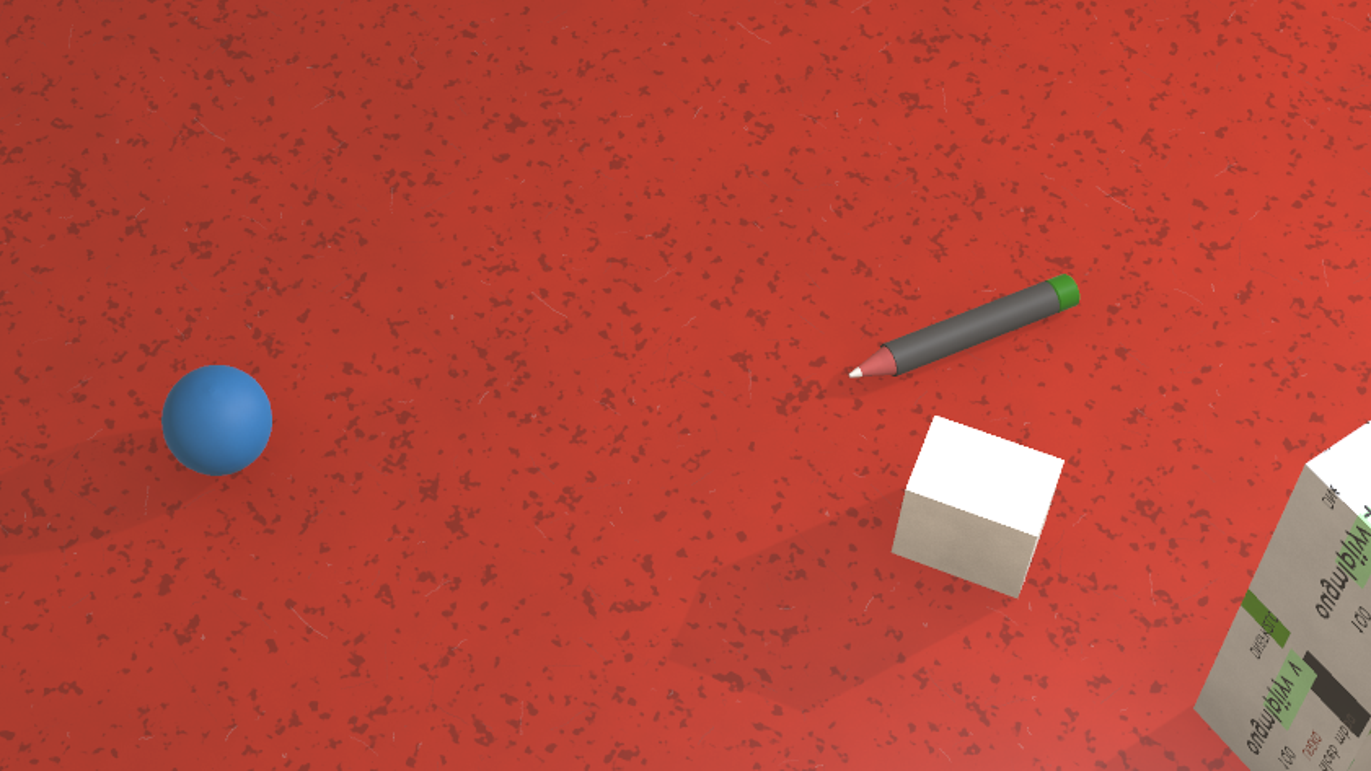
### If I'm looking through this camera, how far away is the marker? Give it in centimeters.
Approx. 104.4 centimeters.

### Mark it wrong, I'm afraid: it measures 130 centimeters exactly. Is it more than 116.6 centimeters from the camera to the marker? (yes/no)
Yes.

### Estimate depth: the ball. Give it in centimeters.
Approx. 124 centimeters.

